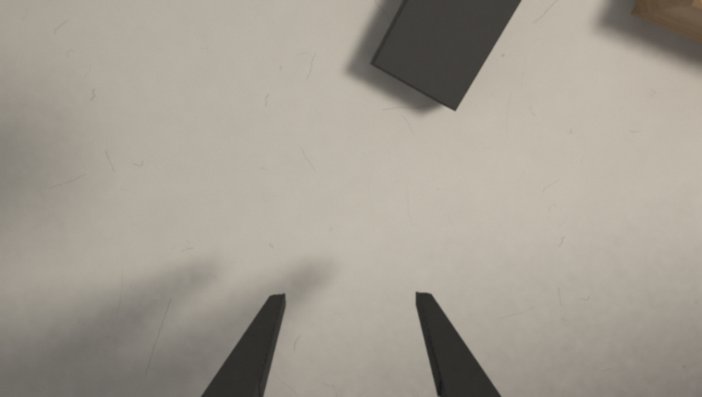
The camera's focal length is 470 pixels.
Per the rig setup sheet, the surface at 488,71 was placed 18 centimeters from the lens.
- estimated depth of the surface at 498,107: 18 centimeters
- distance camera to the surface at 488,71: 18 centimeters
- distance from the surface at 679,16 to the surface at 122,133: 20 centimeters
